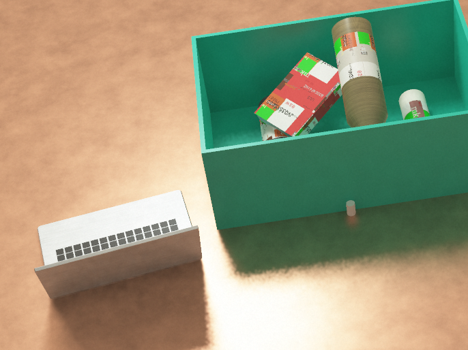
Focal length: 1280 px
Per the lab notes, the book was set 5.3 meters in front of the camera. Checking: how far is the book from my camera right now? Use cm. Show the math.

Distance ≈ 530.0 cm, as given
Answer: 530.0 cm
